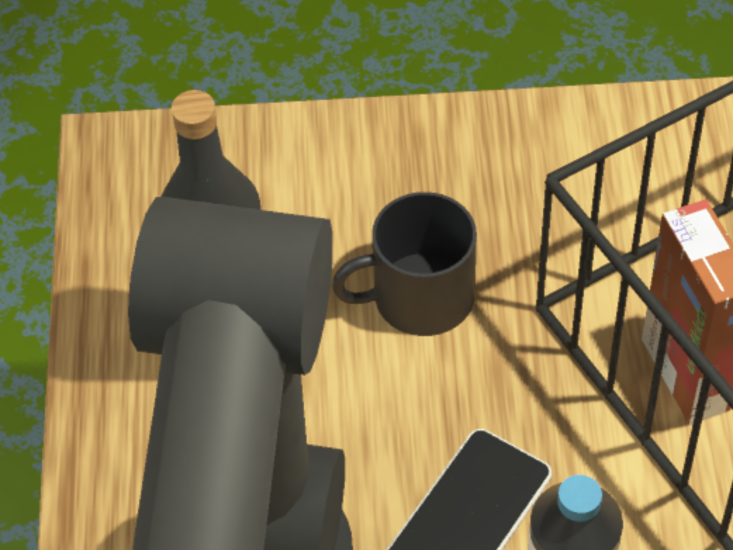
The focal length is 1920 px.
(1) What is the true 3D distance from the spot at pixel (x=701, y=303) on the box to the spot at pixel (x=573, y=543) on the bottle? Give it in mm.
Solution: 204 mm
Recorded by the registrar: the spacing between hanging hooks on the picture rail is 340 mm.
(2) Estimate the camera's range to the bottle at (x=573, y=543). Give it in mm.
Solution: 1348 mm
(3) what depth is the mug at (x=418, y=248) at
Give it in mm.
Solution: 1614 mm
